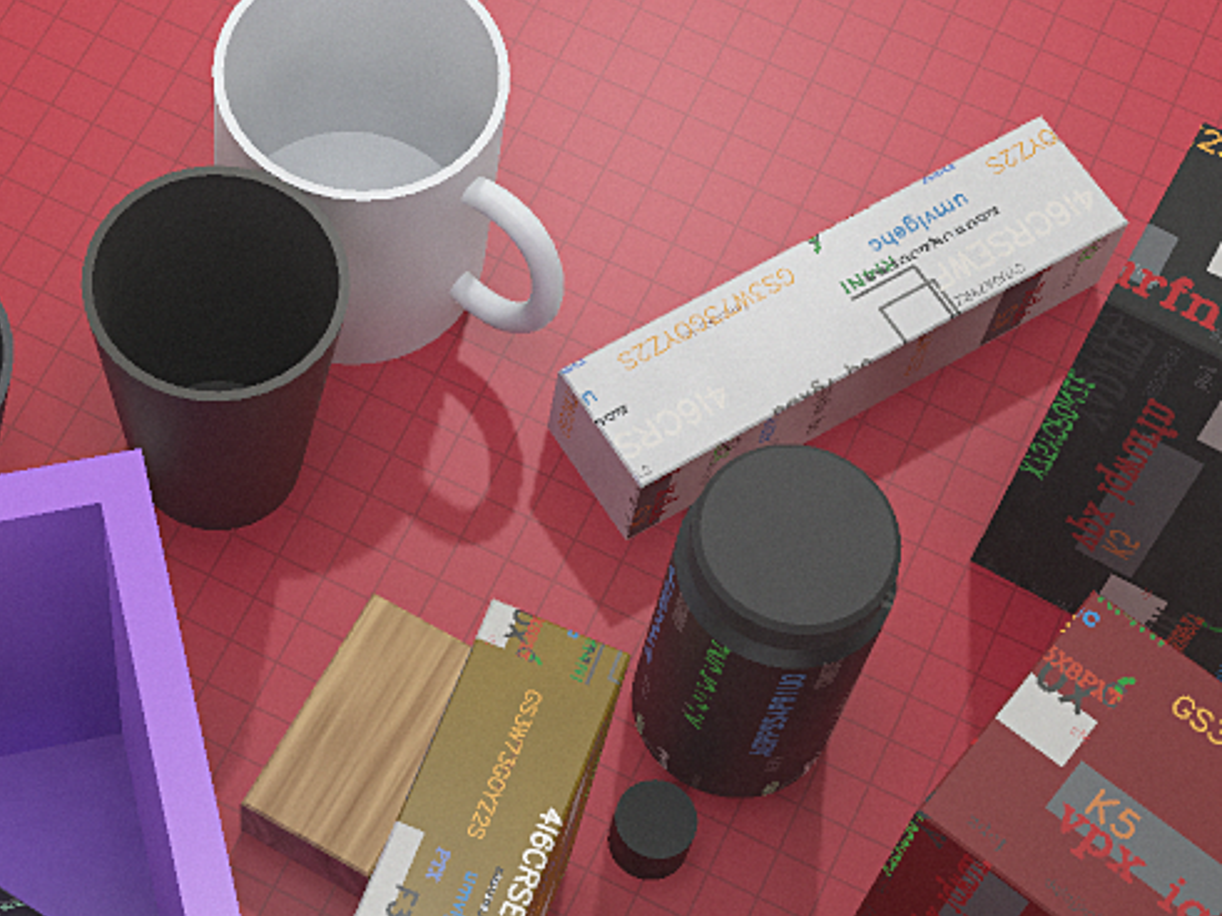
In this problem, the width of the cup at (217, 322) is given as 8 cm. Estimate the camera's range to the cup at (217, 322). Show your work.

Physical size = 8.0 cm (as stated)
Edge pixels: (107, 380), (347, 305)
Size in the image = √((347 − 107)² + (380 − 305)²) = 251 px
Focal length ≈ 3070 px
Depth = focal length × physical size ÷ size in the image = 3070 × 8.0 ÷ 251 = 97.8 cm
